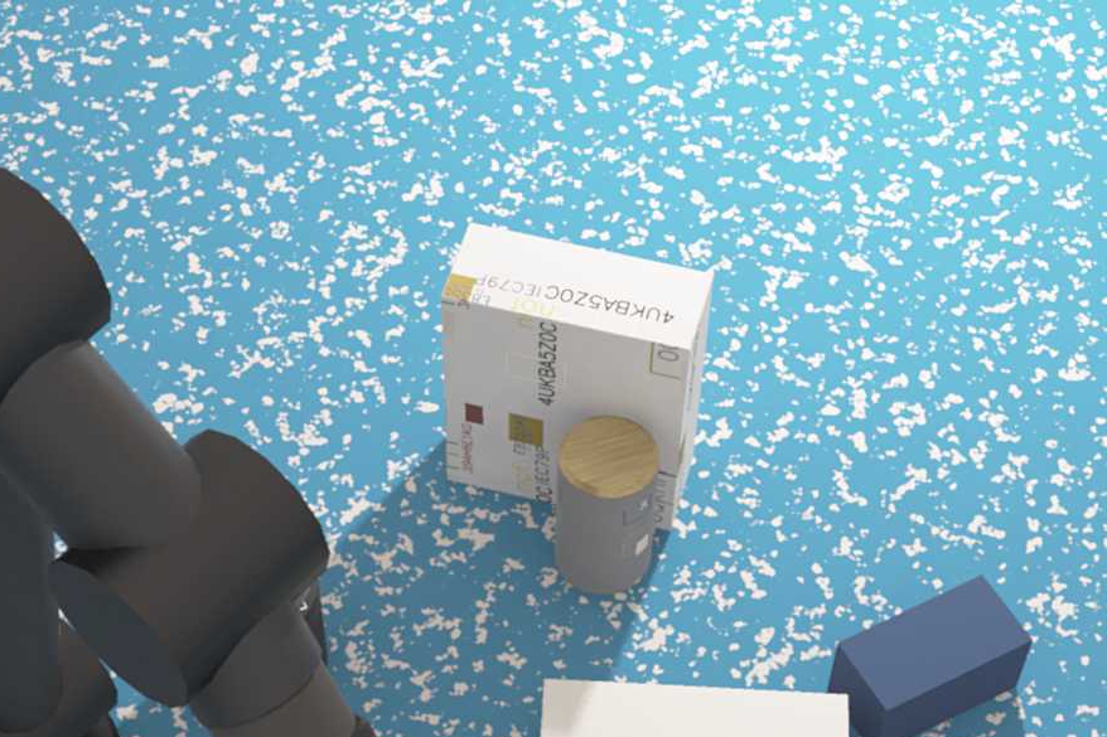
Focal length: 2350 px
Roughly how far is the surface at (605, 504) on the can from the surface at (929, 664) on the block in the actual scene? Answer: 0.23 meters
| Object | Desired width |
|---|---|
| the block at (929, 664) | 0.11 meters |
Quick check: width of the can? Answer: 0.06 meters
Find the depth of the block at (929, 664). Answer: 1.51 meters
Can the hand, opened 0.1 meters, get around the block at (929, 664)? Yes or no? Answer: yes
